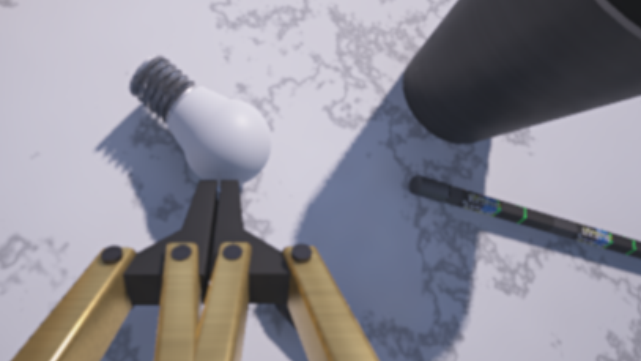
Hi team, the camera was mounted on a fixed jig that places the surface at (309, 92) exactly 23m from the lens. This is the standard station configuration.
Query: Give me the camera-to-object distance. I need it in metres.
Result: About 0.15m, going by the photo. Is 23m a typo?
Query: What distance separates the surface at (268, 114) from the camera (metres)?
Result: That's 0.14m.
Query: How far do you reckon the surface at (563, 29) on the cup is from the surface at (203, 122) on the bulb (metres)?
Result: Approximately 0.09m.
